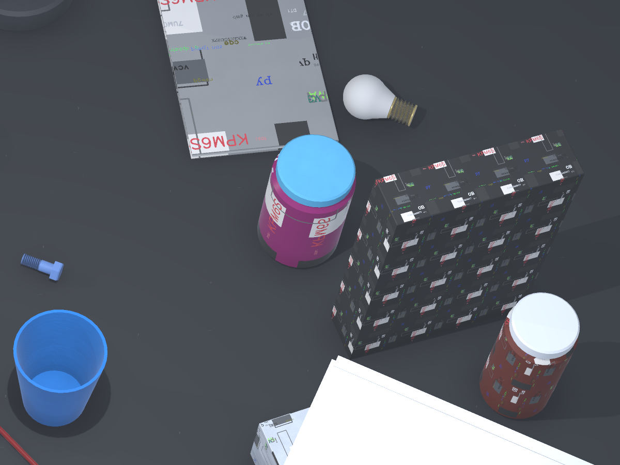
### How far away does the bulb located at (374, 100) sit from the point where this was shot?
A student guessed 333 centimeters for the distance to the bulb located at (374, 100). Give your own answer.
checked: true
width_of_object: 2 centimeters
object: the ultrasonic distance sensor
262 centimeters

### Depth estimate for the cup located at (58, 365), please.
243 centimeters

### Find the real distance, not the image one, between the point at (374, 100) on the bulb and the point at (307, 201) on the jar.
23 centimeters

